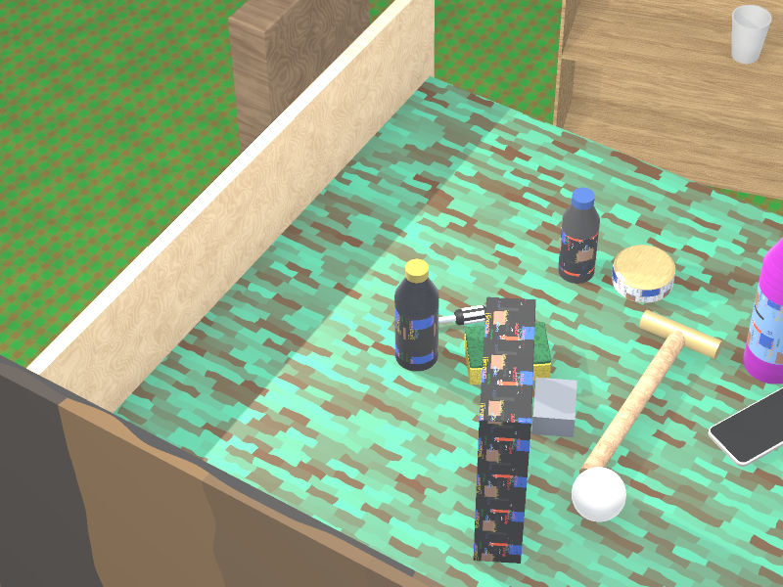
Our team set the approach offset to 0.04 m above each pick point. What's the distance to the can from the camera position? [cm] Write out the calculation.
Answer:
Real span: about 8.3 cm
Endpoints: (612, 268), (673, 278)
Apparent span = sqrt((673 - 612)^2 + (278 - 268)^2) = 62 px
Focal length: about 1780 px
Depth = focal length * real span / apparent span = 1780 * 8.3 / 62 = 238.3 cm
